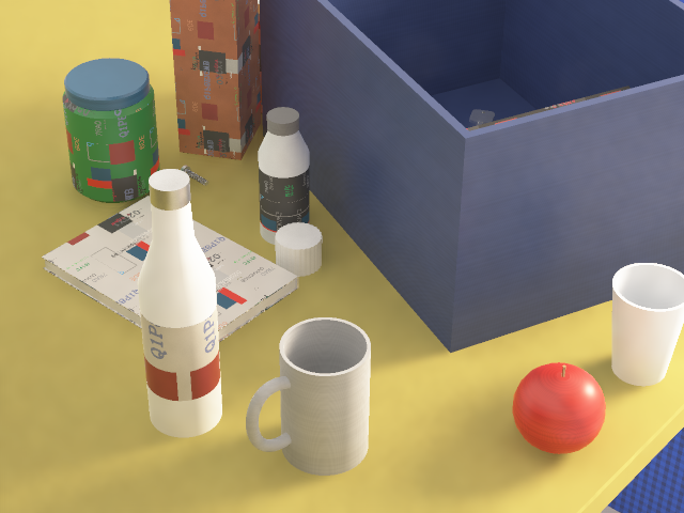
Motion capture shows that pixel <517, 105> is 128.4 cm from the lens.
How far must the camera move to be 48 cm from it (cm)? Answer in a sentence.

That would be 80.4 cm.

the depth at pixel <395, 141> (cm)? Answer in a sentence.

Pixel <395, 141> sits 100.4 cm from the camera.

